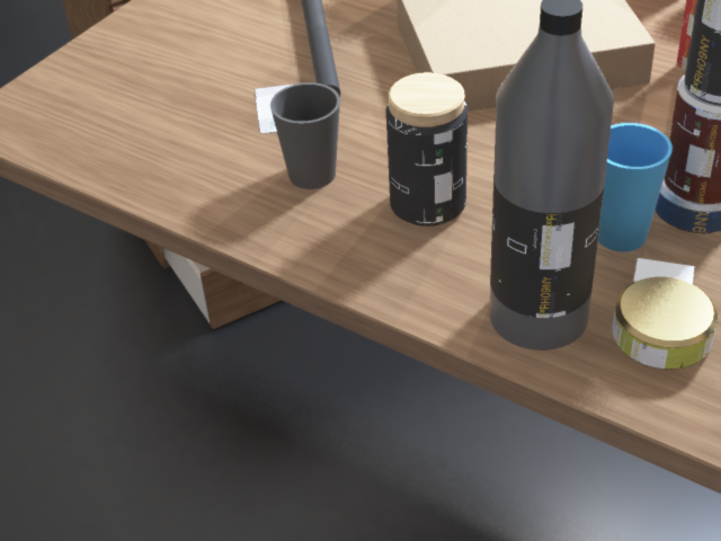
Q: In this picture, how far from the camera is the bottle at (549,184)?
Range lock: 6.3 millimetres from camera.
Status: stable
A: 6.3 millimetres can't be right. It looks like about 880 millimetres.
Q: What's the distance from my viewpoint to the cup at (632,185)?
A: 1026 millimetres
